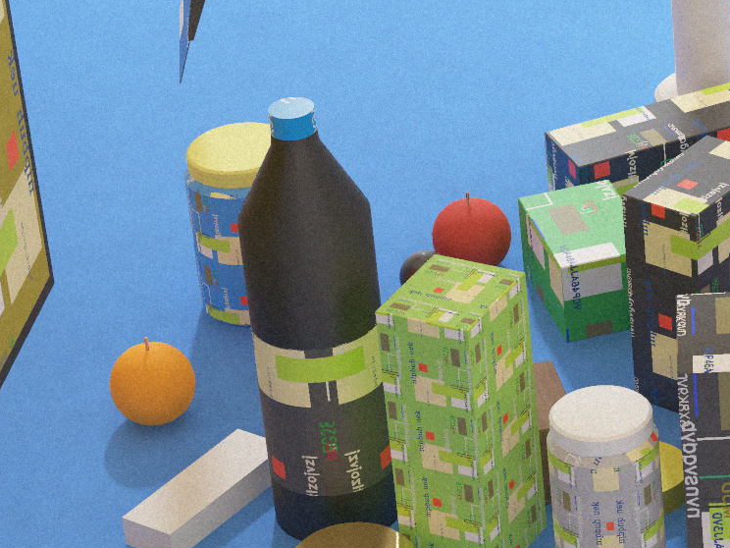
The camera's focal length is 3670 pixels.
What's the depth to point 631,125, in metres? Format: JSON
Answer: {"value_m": 2.8}
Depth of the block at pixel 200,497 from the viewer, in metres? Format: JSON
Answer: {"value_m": 2.5}
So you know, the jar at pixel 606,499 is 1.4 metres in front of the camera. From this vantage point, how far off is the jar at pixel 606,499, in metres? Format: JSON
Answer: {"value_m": 1.4}
